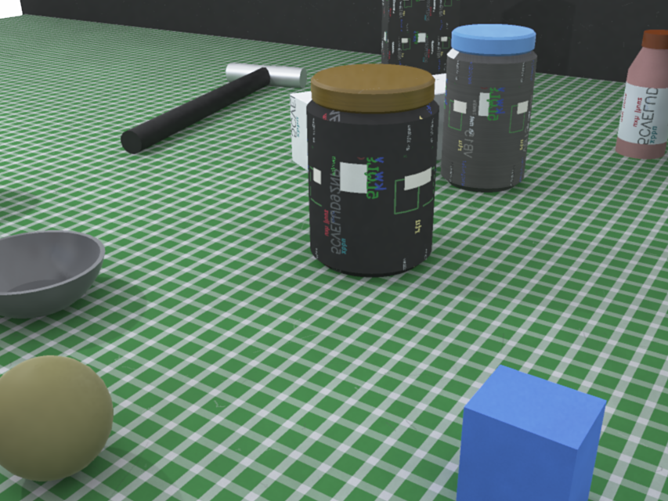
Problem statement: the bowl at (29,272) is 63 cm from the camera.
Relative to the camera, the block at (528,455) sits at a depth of 35.5 cm.
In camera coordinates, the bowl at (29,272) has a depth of 63 cm.
